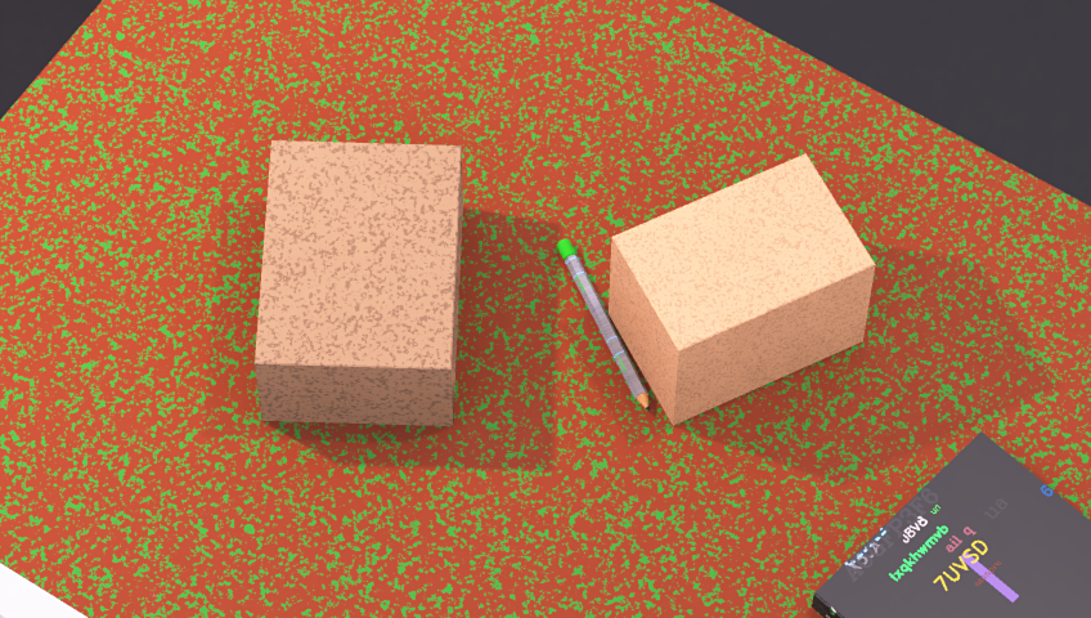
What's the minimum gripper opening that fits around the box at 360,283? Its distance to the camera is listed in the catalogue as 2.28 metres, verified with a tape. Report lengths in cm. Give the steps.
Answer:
Distance = 228.0 cm, as given
Opposite edges: (261, 278), (458, 287)
Apparent span = √((458 − 261)² + (287 − 278)²) = 197 px
Focal length ≈ 3790 px
Real span = distance × apparent span ÷ focal length = 228.0 × 197 ÷ 3790 = 11.9 cm
